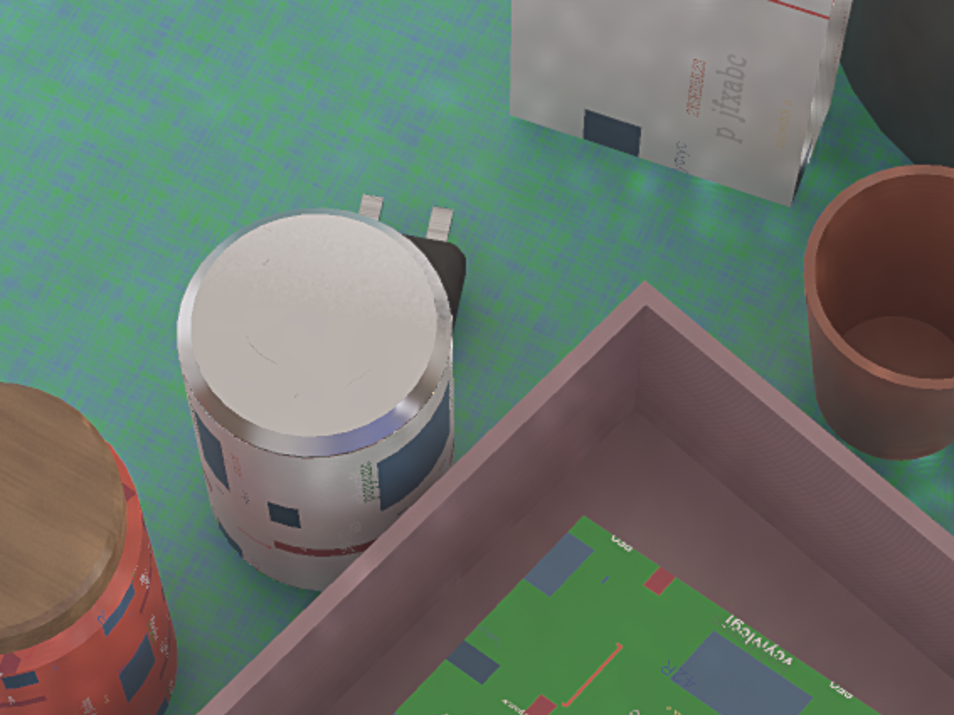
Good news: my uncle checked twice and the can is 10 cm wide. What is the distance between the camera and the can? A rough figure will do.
109 cm.
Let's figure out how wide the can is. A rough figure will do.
10 cm.
